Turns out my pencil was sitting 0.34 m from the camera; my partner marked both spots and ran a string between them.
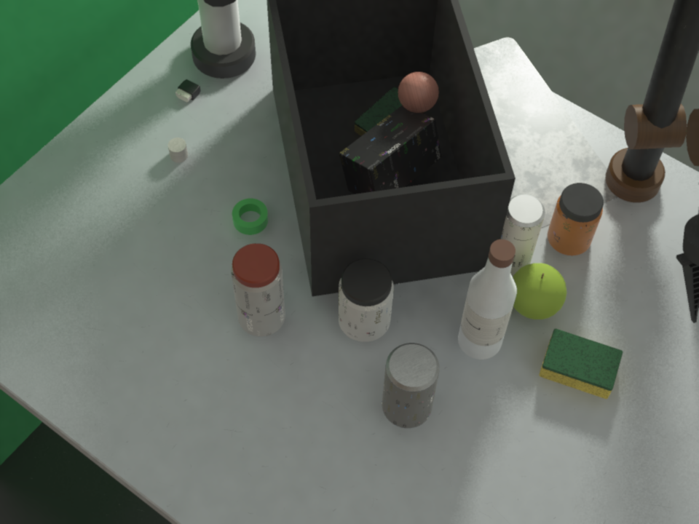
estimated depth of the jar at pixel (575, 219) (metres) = 1.48
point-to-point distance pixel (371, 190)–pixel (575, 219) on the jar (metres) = 0.28
